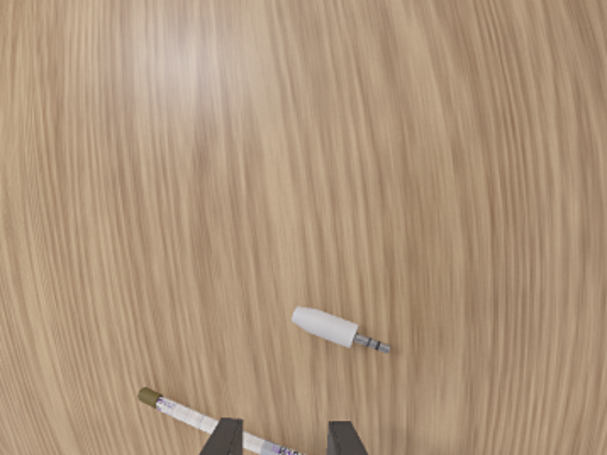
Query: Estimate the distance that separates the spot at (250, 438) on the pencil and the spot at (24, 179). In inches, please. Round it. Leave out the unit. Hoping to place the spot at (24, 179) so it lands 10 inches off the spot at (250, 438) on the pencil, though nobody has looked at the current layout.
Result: 7
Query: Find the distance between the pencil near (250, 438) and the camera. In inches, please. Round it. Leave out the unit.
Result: 6
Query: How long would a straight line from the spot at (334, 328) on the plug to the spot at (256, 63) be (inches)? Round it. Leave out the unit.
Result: 4
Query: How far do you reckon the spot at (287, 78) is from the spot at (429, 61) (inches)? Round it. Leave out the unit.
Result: 2
